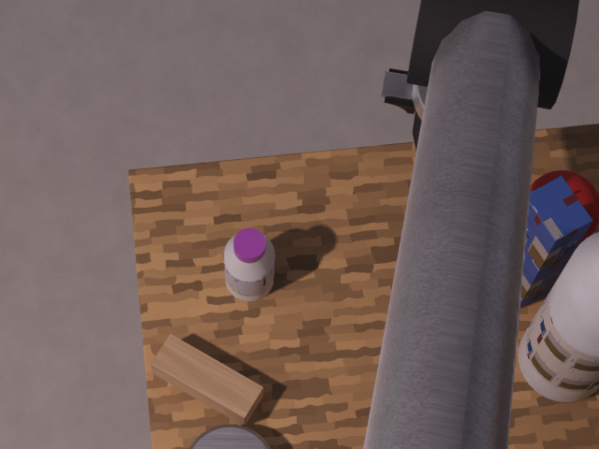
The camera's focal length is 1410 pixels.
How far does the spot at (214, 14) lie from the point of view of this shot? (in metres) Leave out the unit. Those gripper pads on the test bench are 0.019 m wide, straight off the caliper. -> 2.467
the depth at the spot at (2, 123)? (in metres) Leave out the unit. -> 2.376
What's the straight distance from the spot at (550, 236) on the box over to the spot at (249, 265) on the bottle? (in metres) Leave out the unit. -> 0.281
